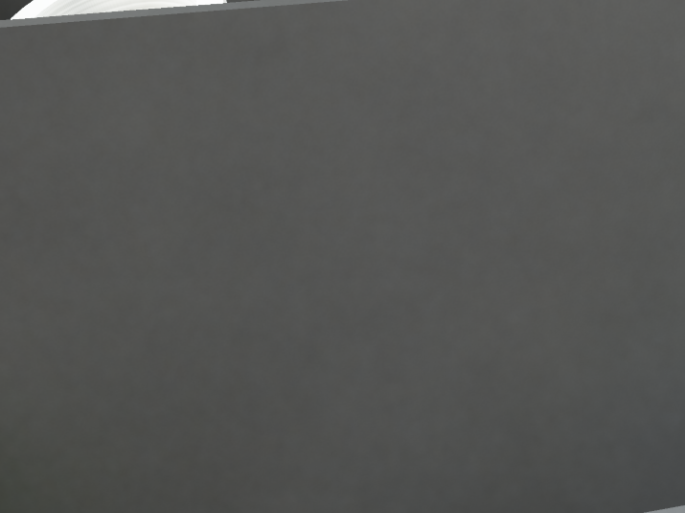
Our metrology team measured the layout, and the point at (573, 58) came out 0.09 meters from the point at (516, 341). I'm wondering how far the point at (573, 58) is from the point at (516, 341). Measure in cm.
9
